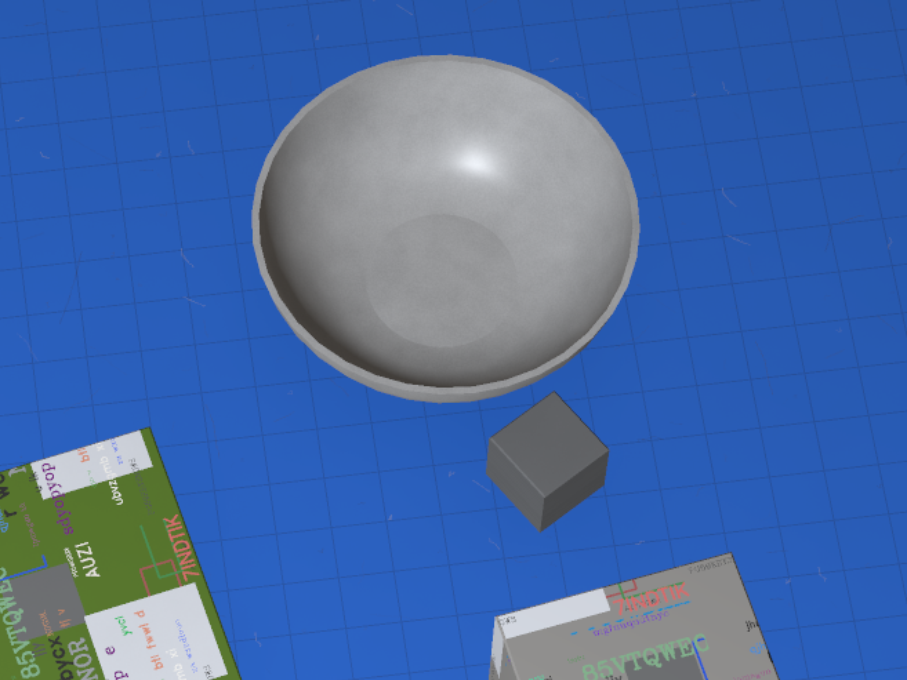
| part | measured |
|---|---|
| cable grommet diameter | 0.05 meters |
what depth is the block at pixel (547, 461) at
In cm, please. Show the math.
Real size ≈ 4.5 cm
Opposite edges: (504, 493), (589, 429)
Size in the image = √((589 - 504)² + (493 - 429)²) = 106 px
Focal length ≈ 4410 px
Depth = focal length · real size / size in the image = 4410 · 4.5 / 106 = 187.2 cm
